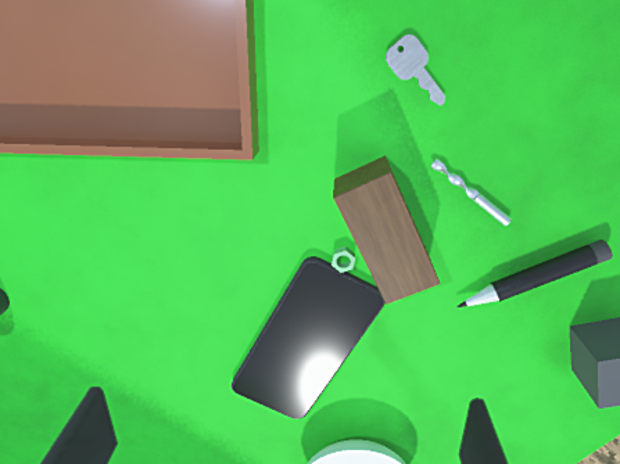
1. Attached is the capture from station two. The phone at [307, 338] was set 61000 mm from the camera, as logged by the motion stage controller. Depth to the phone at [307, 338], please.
About 365 mm, going by the photo. Is 61000 mm a typo?
